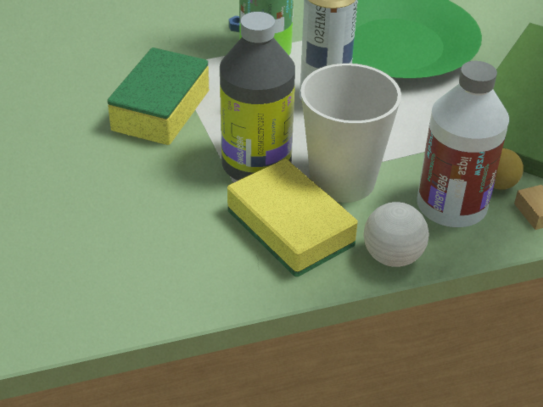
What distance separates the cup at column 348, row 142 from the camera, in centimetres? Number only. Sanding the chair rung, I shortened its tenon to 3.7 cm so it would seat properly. 82.7
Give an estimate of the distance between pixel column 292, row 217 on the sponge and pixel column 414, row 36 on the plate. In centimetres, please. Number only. 37.1
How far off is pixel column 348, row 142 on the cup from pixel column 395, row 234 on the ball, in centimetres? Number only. 9.5
